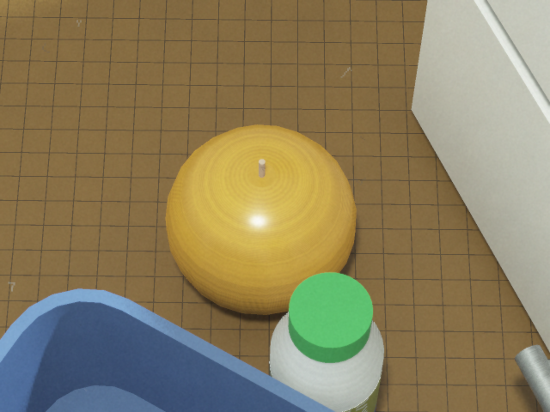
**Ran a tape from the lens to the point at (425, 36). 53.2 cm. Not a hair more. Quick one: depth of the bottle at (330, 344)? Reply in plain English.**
The depth is 44.7 cm.

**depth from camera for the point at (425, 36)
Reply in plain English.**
It's 53.2 cm away.

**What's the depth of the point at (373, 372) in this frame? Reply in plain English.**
The camera is 46.8 cm from the point at (373, 372).

